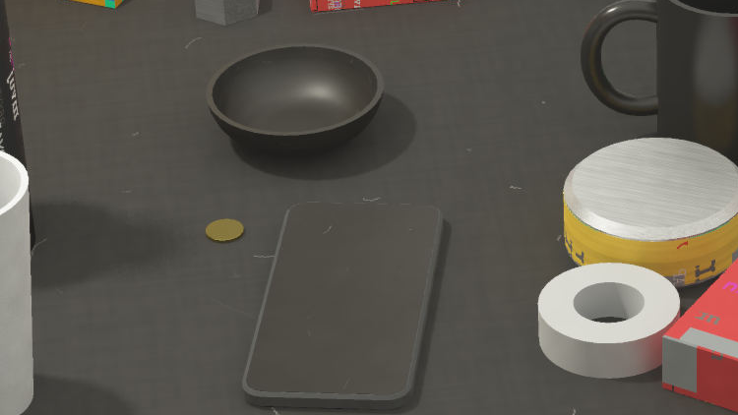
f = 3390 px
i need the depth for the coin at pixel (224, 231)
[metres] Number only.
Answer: 1.61
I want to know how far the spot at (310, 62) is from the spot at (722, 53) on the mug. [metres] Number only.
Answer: 0.23
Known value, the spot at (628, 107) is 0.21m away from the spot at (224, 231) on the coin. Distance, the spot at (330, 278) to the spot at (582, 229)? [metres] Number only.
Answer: 0.12
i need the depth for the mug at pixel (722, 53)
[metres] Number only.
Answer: 1.62
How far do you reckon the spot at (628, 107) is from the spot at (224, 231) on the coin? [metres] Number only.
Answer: 0.21
